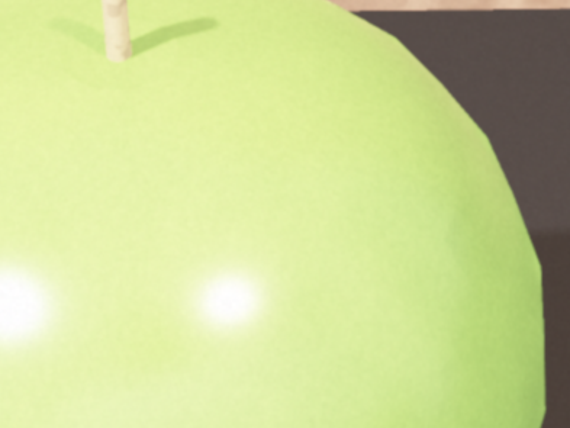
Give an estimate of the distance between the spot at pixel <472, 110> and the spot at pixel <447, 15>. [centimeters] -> 1.9 cm
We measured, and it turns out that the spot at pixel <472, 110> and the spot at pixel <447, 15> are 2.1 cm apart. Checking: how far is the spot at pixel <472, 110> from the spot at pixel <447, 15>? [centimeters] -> 2.1 cm
